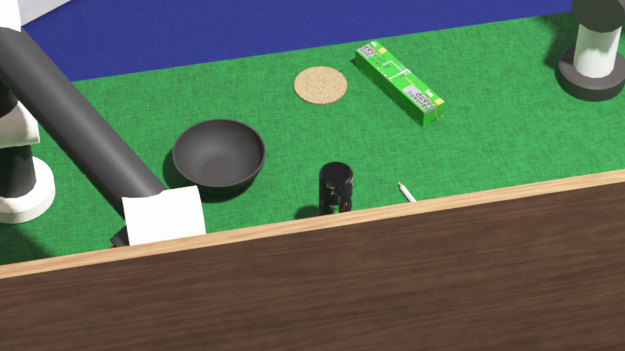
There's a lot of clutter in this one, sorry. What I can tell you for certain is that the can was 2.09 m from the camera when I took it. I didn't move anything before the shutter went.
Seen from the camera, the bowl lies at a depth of 2.28 m.
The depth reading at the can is 2.09 m.
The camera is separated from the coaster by 2.37 m.
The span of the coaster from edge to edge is 0.08 m.
